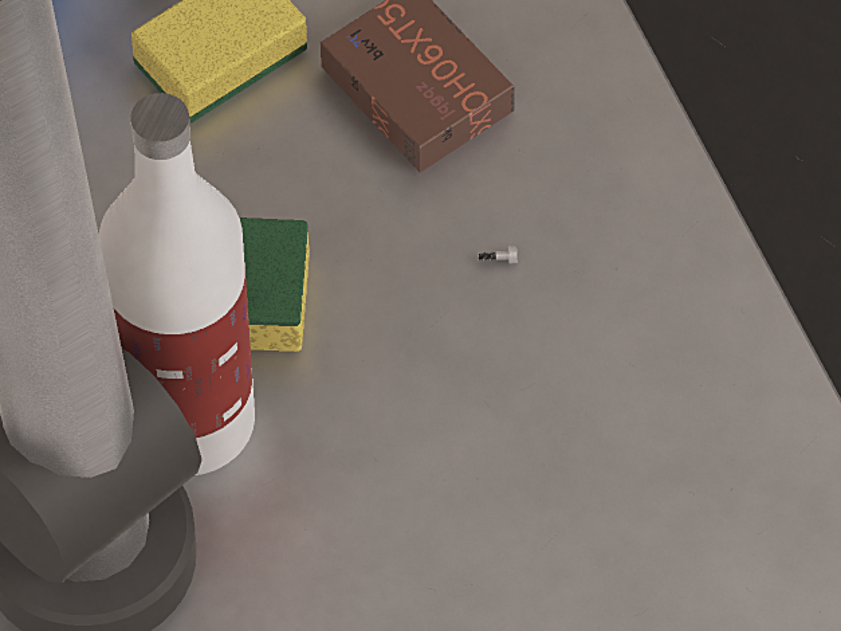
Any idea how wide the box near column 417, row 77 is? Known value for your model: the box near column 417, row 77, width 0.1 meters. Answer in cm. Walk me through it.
True size ≈ 10.0 cm (given)
So the width is 10.0 cm.
